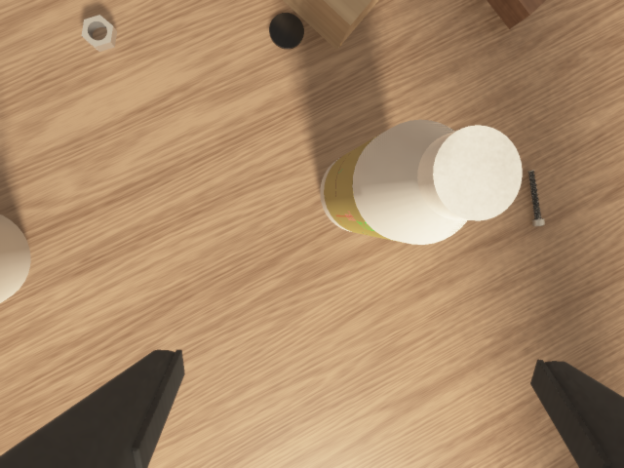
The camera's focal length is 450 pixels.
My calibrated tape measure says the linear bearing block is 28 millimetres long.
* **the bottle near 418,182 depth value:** 152 millimetres
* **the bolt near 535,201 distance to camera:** 305 millimetres
